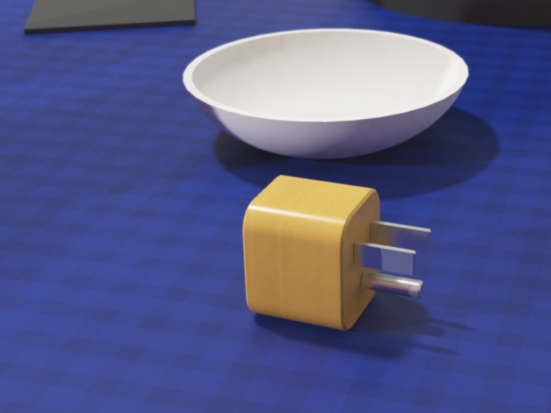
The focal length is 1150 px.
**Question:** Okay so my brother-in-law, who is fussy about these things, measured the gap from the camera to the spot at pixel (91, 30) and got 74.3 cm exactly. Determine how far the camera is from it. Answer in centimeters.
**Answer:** 74.3 centimetres

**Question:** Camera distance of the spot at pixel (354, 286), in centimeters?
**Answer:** 39.7 centimetres

